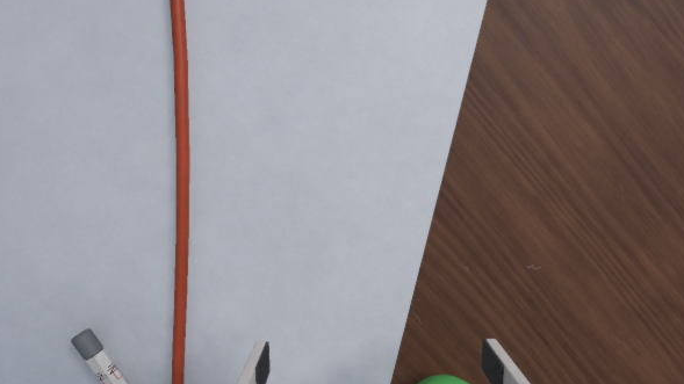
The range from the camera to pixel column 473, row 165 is 194 mm.
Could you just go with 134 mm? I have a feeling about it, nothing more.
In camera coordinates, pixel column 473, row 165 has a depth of 194 mm.
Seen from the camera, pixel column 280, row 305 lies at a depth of 207 mm.
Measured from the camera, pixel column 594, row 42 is 184 mm away.
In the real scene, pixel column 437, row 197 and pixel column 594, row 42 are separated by 104 mm, point to point.
